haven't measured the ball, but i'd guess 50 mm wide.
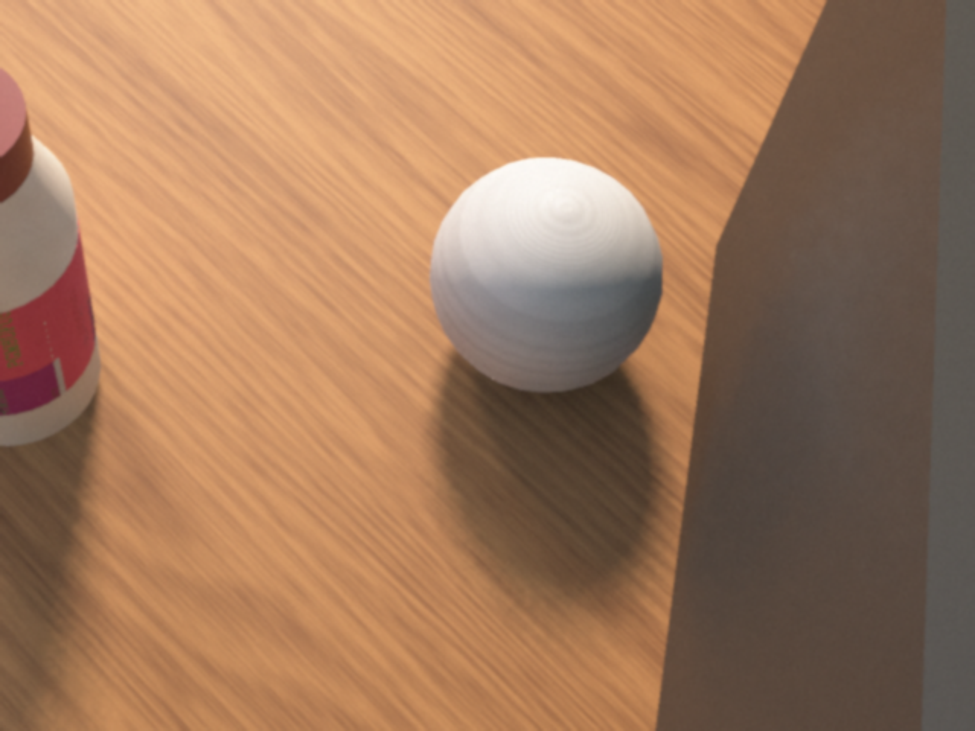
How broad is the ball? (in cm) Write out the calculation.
Depth ≈ 36.9 cm
Opposite edges: (430, 275), (661, 275)
Size in the image = 661 − 430 = 231 px
Focal length ≈ 1560 px
True size = depth × size in the image / focal length = 36.9 × 231 / 1560 = 5.5 cm
